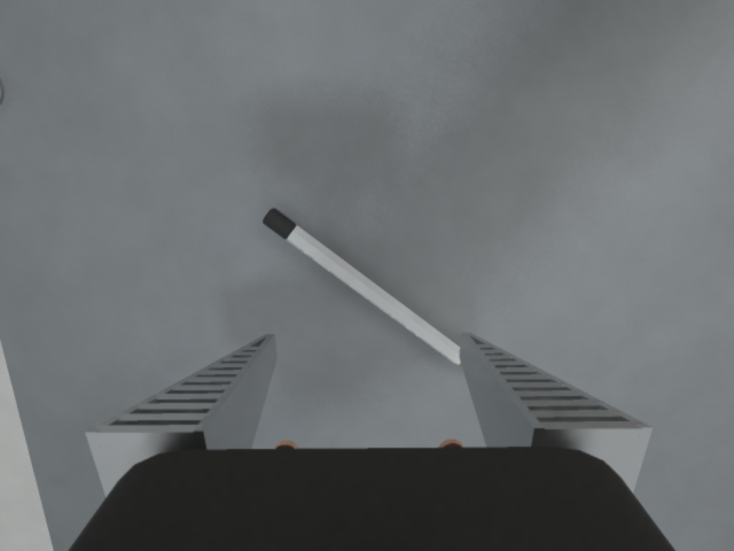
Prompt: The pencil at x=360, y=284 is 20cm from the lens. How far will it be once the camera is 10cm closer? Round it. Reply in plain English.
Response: It works out to 10cm.

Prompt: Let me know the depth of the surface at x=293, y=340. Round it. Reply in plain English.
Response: That's 22cm.

